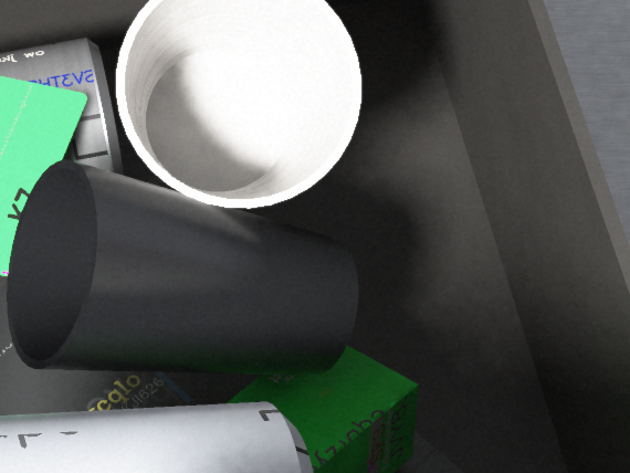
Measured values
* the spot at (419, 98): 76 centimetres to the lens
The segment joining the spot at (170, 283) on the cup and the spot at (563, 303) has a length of 12 centimetres.
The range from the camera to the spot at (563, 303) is 65 centimetres.
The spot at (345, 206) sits 74 centimetres from the camera.
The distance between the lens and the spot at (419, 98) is 76 centimetres.
